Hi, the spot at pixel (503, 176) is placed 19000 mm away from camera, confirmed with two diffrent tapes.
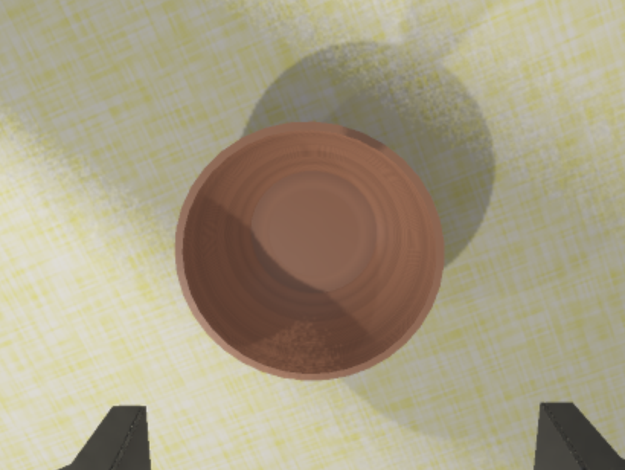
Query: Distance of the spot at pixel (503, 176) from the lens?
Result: Roughly 287 mm. The 19000 mm figure must have the wrong number or unit.
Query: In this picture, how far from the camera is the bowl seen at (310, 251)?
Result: 295 mm.
